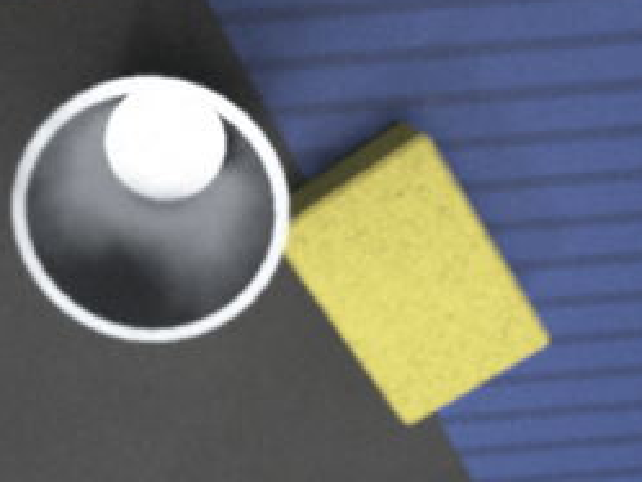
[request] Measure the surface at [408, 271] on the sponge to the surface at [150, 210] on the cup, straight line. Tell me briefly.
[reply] Somewhere around 9.9 cm.
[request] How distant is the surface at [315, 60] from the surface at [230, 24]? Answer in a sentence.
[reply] My estimate is 3.5 cm.
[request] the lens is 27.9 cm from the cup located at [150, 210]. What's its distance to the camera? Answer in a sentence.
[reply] The depth is 27.9 cm.
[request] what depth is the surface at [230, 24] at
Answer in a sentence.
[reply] It's 27.7 cm away.
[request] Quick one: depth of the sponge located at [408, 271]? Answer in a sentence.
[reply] The depth is 28.4 cm.
